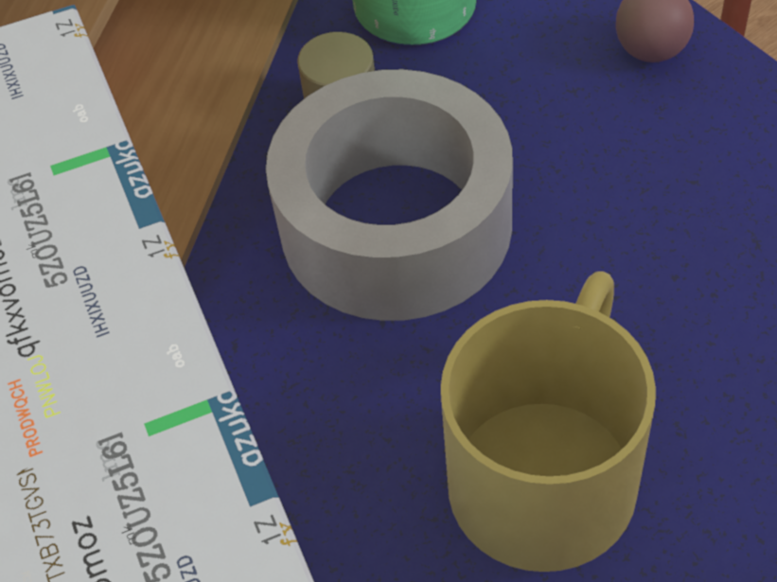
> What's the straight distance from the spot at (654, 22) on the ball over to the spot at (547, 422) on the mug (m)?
About 0.222 m
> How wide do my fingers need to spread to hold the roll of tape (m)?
About 0.106 m
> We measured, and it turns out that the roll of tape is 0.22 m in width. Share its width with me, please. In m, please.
0.22 m
